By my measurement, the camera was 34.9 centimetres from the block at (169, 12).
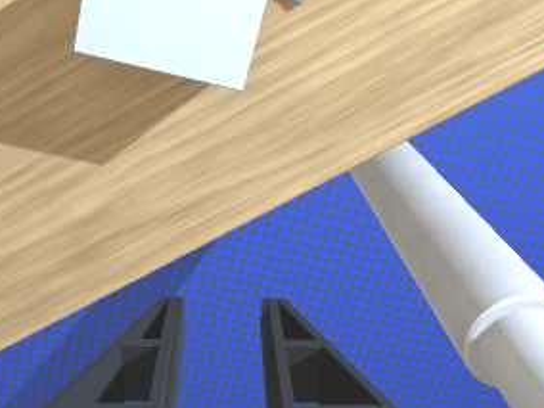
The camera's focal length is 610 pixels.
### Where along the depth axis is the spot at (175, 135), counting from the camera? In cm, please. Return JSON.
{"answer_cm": 46.2}

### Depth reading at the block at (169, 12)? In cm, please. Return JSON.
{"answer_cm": 34.9}

